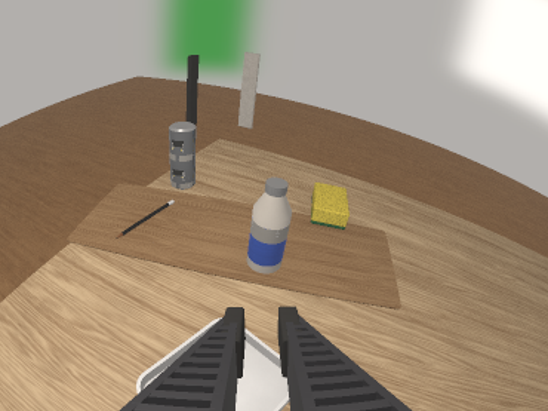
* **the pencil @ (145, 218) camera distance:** 537 mm.
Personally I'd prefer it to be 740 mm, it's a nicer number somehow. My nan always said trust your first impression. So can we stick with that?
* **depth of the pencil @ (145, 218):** 537 mm.
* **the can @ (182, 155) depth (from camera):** 600 mm.
